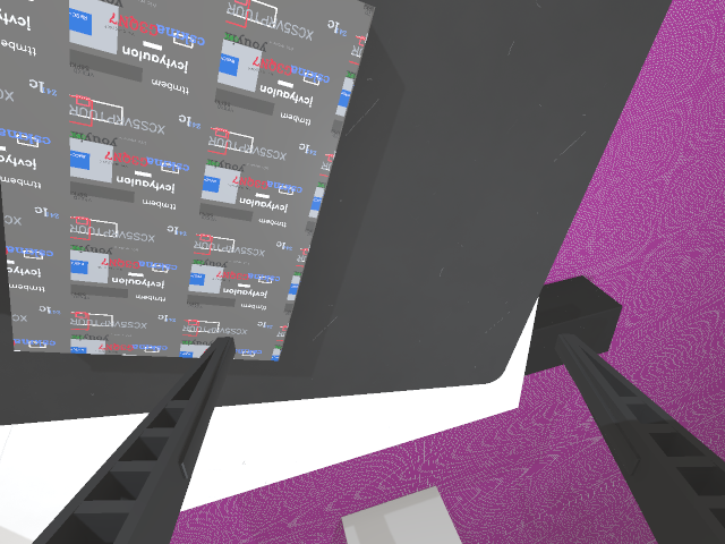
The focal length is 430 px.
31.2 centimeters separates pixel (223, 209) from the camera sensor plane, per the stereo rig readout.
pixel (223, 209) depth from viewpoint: 31.2 centimeters
